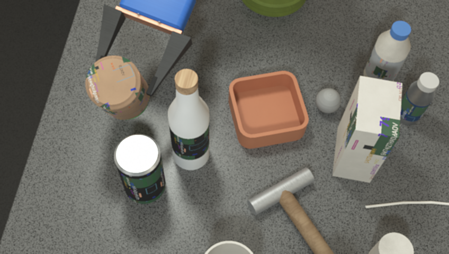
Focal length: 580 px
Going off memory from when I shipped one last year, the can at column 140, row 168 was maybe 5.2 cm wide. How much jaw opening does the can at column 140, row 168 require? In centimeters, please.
6.5 cm
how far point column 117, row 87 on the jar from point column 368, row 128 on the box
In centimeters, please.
35.2 cm
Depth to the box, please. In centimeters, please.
79.6 cm
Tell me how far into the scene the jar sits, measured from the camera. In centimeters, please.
80.3 cm
